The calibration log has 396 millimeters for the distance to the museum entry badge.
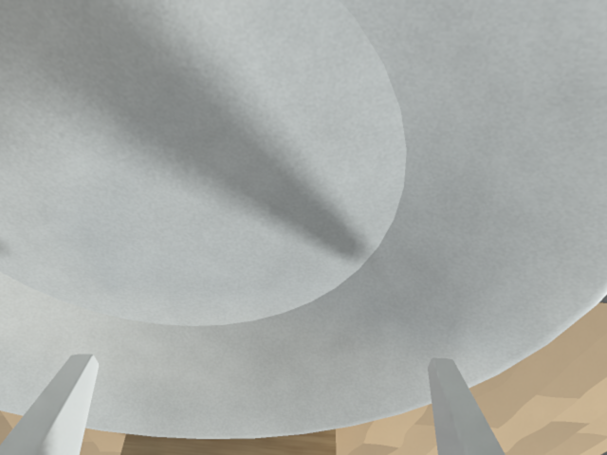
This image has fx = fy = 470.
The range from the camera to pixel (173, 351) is 142 millimeters.
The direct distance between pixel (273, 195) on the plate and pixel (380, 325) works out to 50 millimeters.
